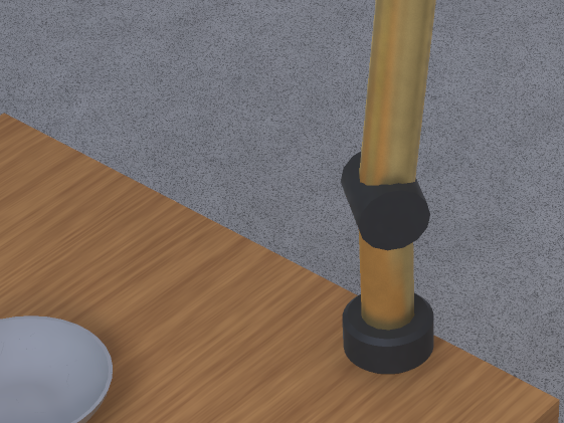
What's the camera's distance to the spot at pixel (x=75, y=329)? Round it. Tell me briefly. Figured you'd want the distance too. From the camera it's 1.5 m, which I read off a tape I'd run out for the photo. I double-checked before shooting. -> Seen from the camera, the spot at pixel (x=75, y=329) lies at a depth of 1.5 m.
